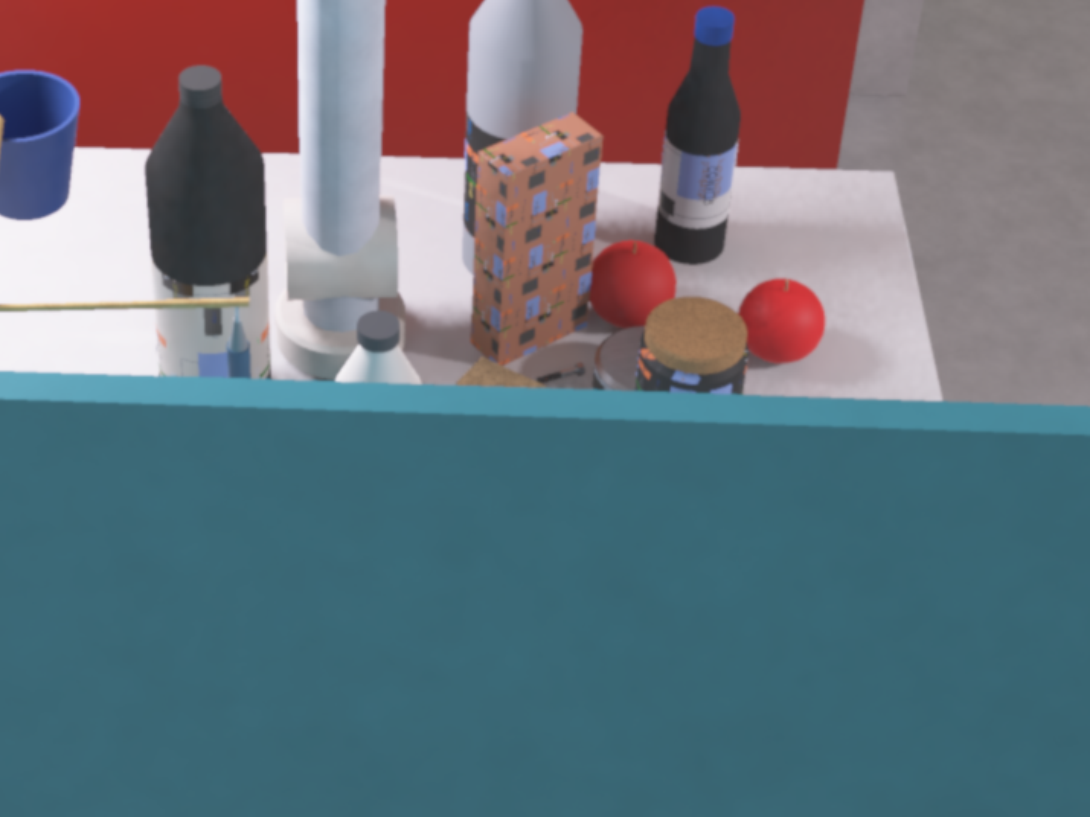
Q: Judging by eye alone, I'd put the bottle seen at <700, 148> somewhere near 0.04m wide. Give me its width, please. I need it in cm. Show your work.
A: Depth: about 190.0 cm
Edge pixels: (665, 131), (737, 139)
Size in the image = sqrt((737 - 665)^2 + (139 - 131)^2) = 72 px
Focal length: about 2340 px
True size = depth * size in the image / focal length = 190.0 * 72 / 2340 = 5.8 cm
